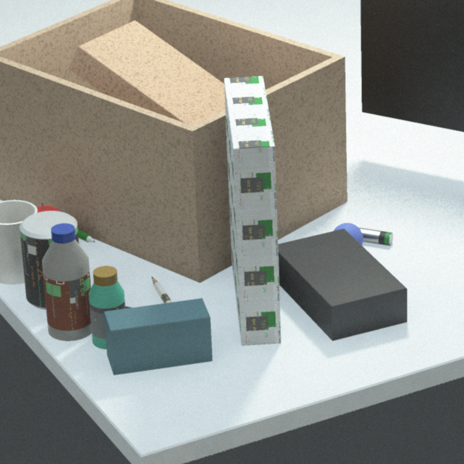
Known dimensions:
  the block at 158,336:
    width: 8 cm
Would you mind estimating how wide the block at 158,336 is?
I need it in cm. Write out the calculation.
True size ~ 8.0 cm (given)
No estimate is needed, so the answer is 8.0 cm.
